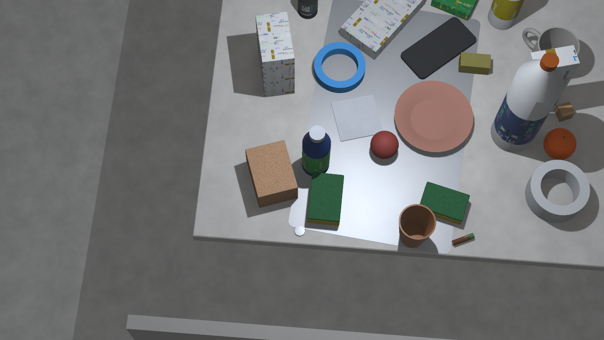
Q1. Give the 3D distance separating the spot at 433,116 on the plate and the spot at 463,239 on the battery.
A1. 0.3m

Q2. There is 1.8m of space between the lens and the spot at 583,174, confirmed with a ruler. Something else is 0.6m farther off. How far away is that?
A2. 2.4m

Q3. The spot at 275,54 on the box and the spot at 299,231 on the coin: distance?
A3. 0.3m

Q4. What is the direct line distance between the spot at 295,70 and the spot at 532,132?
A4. 0.5m

